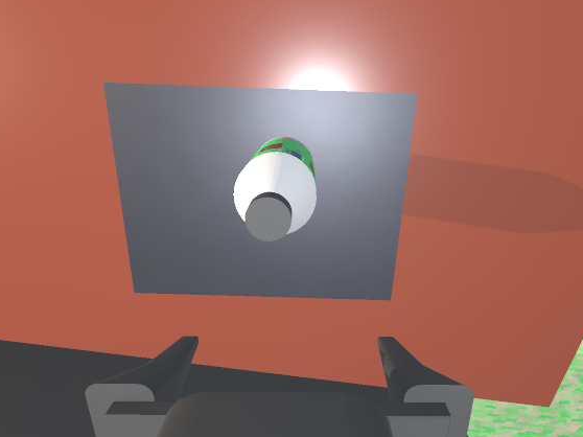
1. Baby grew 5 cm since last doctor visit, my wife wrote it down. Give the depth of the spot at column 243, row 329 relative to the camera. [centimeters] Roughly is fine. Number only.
47
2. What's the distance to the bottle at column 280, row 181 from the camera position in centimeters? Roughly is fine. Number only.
26
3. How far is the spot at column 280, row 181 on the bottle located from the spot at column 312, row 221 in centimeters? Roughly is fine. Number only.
17
